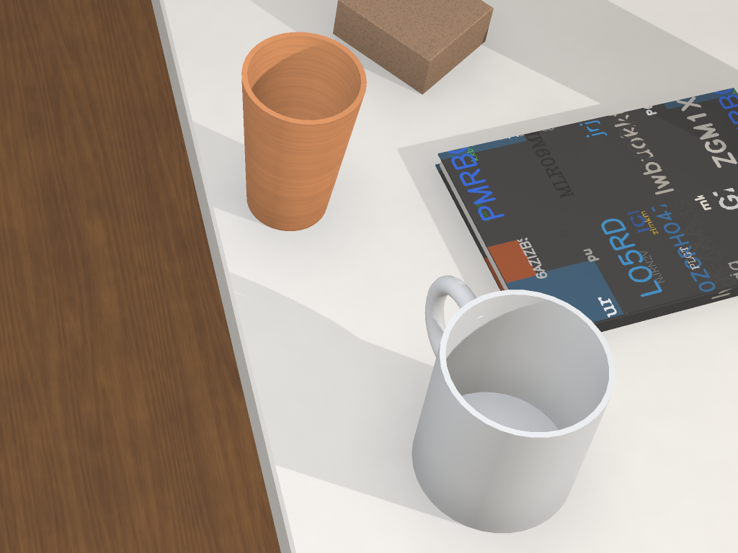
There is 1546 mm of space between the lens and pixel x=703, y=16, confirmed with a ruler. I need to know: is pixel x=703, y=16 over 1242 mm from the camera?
Yes.
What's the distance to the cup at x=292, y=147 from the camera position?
That's 1257 mm.
